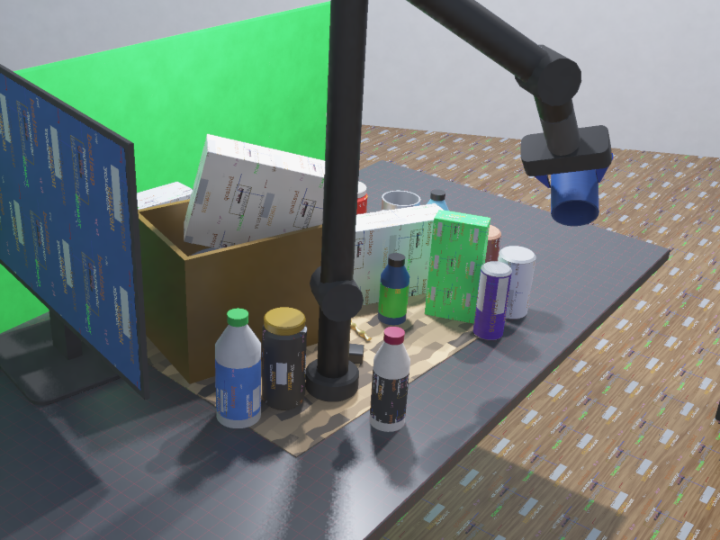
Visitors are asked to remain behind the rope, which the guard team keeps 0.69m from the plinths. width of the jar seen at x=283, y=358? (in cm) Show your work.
Distance from the camera ≈ 138.6 cm
Edges: (262, 358), (305, 358)
Size in pixels = 305 − 262 = 43 px
Focal length ≈ 930 px
Physical size = distance from the camera × size in pixels ÷ focal length = 138.6 × 43 ÷ 930 = 6.4 cm
